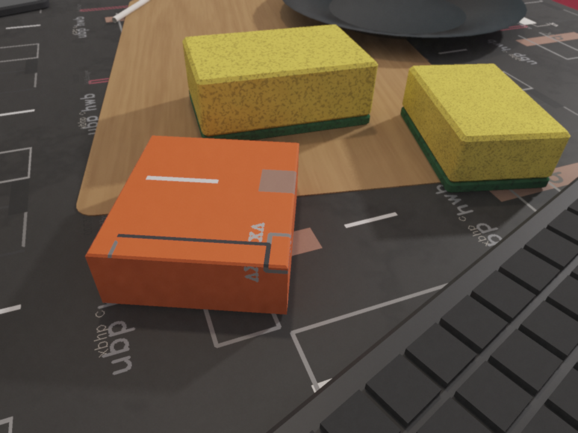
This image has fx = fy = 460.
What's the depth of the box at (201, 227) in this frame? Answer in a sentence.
I'd estimate 17.5 centimeters.
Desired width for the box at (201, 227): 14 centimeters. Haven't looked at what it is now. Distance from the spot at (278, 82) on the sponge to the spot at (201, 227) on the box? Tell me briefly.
Close to 11.4 centimeters.
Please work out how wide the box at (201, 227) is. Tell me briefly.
Somewhere near 7.2 centimeters.
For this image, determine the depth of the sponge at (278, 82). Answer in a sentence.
I'd say 25.5 centimeters.
